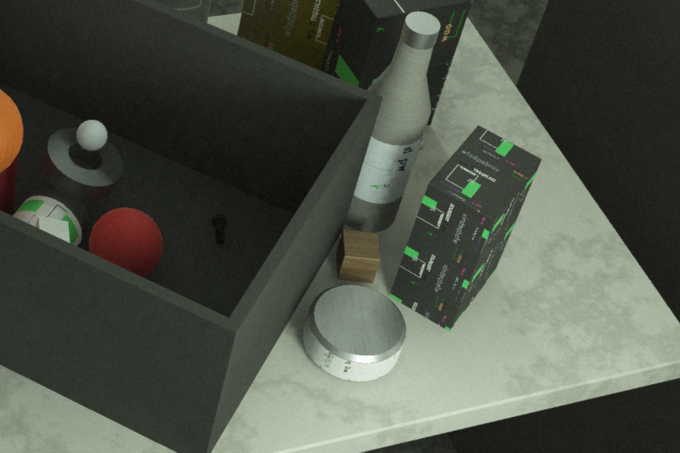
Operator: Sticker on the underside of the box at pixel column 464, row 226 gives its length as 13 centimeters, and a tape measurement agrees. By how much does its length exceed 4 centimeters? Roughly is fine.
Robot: It works out to 9 centimeters.
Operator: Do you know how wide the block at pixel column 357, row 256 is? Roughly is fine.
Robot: 3 centimeters wide.
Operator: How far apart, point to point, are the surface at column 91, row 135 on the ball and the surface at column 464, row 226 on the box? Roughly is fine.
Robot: 25 centimeters
